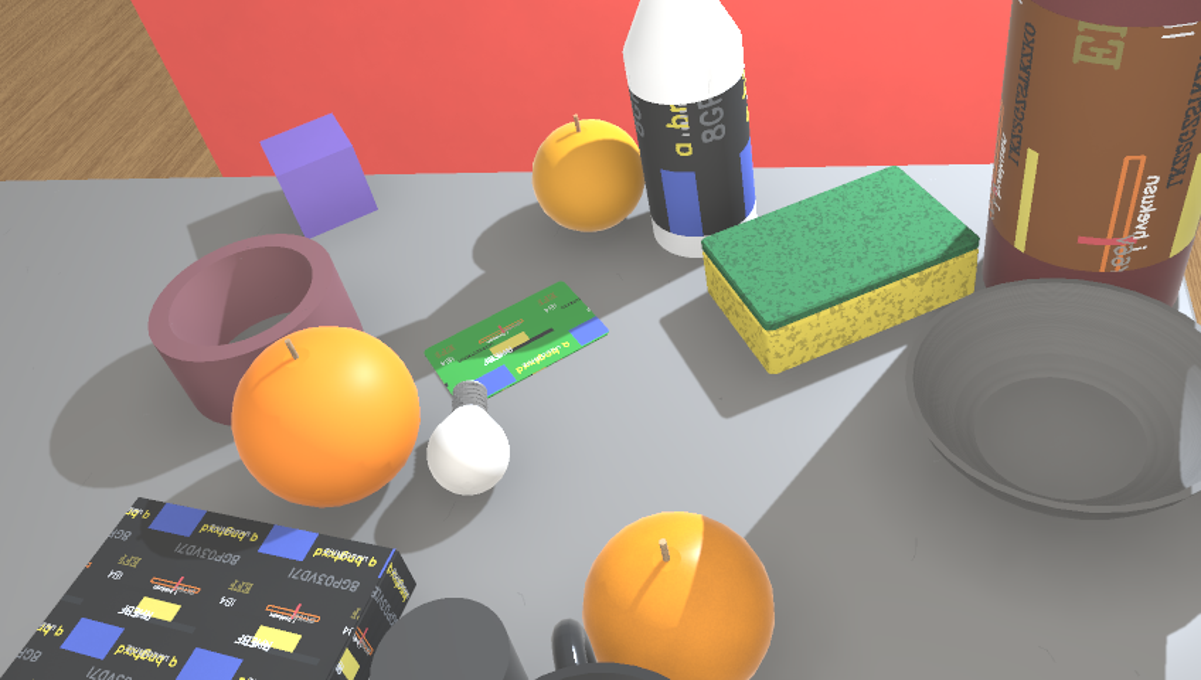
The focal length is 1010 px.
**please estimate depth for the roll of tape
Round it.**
Approximately 57 cm.

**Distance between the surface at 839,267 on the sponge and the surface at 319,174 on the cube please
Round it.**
Approximately 32 cm.

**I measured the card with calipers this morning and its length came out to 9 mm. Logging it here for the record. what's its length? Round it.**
Roughly 9 cm. The 9 mm figure must have the wrong number or unit.

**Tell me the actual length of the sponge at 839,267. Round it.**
Approximately 12 cm.

